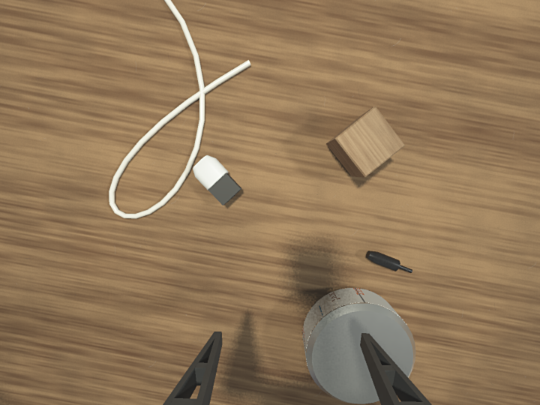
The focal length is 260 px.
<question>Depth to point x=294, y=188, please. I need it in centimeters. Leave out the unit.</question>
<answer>22.1</answer>
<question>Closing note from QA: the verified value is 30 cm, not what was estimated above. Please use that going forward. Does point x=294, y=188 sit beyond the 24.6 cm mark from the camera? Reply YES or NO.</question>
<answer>YES.</answer>
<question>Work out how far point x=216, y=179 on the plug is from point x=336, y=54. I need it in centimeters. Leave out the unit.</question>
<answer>18.7</answer>
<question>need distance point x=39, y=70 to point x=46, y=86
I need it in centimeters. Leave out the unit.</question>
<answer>1.9</answer>
